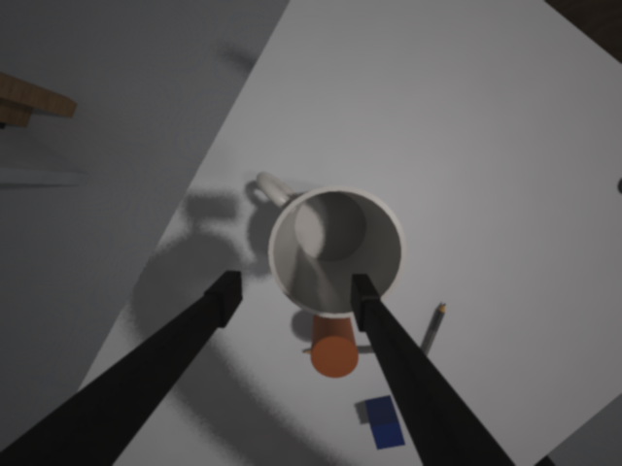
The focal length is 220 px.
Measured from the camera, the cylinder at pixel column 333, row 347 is 19.9 centimetres away.
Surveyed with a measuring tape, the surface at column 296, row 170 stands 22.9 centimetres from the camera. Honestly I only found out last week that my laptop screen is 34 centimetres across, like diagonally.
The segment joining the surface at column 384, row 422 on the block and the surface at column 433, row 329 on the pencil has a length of 11.8 centimetres.
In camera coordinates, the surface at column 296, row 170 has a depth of 22.9 centimetres.
